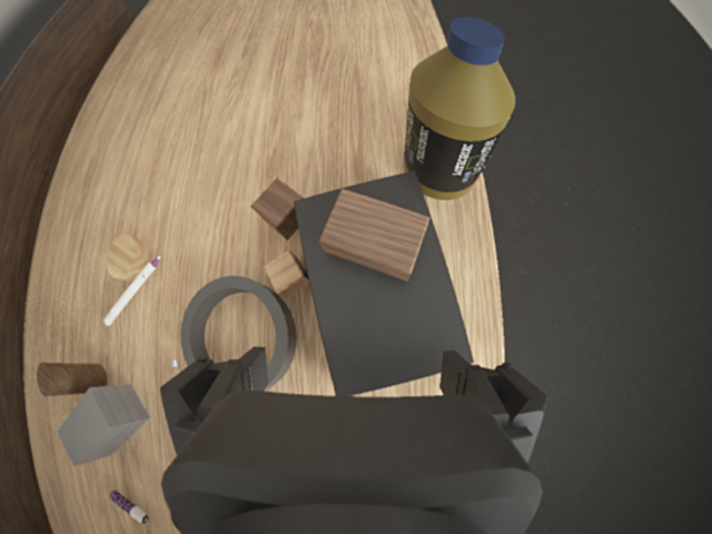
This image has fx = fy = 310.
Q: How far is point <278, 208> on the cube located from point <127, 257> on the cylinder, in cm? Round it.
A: 17
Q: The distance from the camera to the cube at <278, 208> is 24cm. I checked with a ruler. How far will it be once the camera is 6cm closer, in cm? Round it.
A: 18
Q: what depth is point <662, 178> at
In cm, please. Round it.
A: 101
